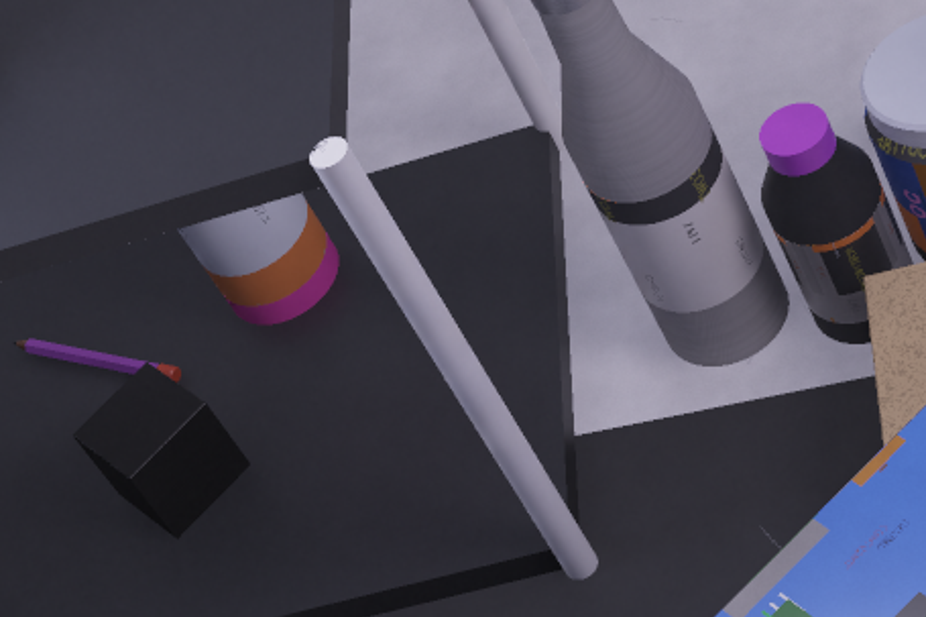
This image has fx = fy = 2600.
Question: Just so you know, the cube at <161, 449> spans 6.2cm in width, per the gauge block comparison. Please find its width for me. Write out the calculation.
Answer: Real size ≈ 6.2 cm (from the question)
No estimate is needed, so the answer is 6.2 cm.
